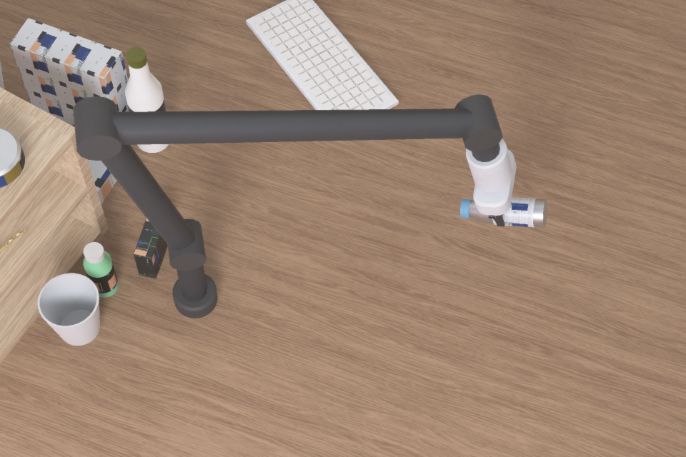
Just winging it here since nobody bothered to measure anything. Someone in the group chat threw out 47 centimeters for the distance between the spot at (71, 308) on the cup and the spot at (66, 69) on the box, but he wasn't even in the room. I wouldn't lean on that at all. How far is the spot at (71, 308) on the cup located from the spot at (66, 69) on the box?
37 centimeters.

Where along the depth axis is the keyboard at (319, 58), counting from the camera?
198 centimeters.

